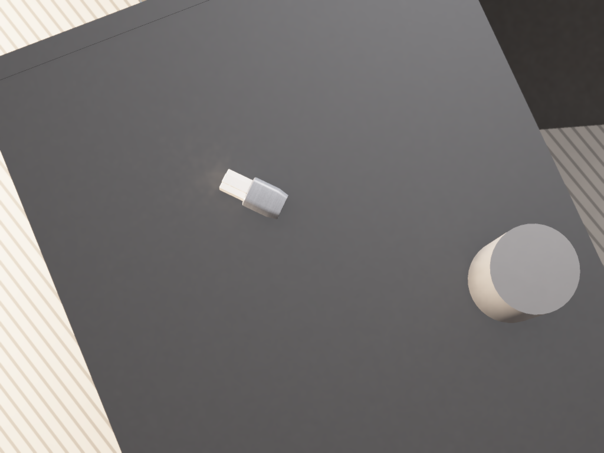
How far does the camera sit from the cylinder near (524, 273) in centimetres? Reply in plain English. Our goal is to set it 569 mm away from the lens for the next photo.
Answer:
57.8 cm.
